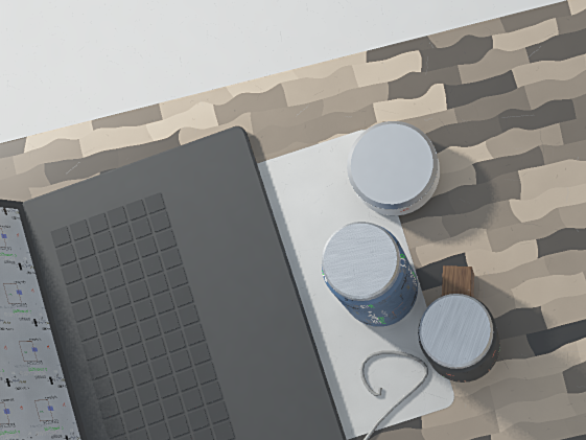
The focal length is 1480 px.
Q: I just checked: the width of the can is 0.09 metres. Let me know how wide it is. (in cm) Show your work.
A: Actual size = 9.0 cm, as given
Answer: 9.0 cm
